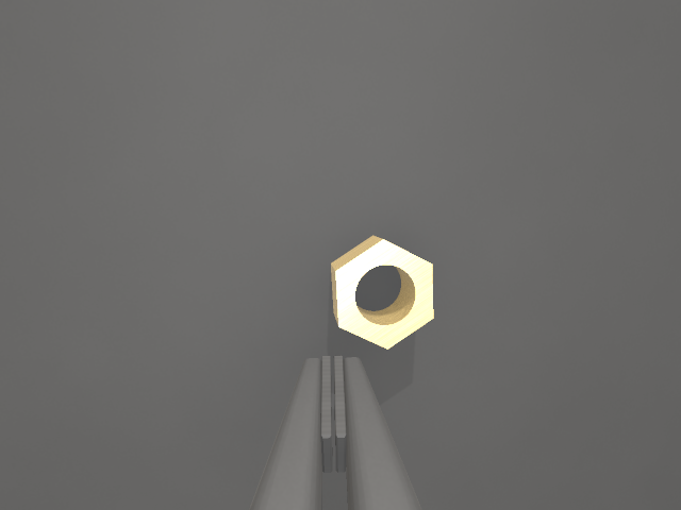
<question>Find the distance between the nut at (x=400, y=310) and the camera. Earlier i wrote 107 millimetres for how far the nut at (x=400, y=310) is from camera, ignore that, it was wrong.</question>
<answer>104 millimetres</answer>
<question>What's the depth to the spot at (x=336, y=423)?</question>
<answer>82 millimetres</answer>
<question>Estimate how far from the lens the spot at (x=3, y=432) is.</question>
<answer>103 millimetres</answer>
